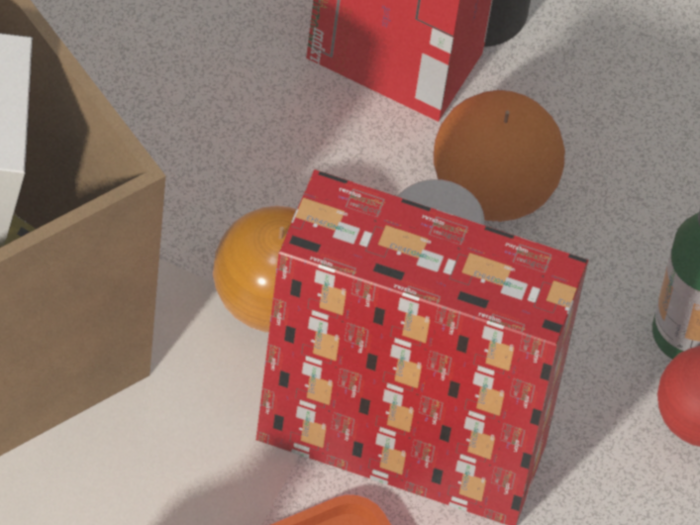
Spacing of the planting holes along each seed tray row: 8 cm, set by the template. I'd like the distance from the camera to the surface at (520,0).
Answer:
Its depth is about 283 cm.
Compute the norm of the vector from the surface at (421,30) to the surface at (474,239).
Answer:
~27 cm
